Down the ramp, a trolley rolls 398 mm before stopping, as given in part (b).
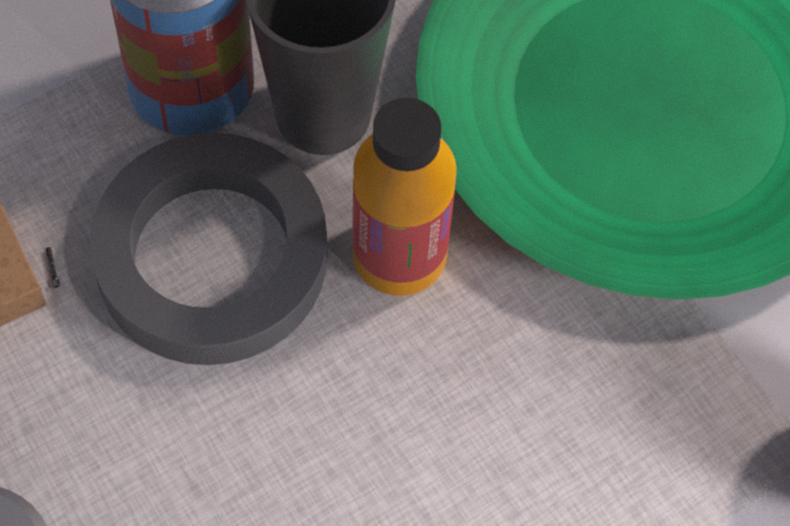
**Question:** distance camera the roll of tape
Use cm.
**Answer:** 86.4 cm.

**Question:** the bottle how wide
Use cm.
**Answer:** 4.5 cm.

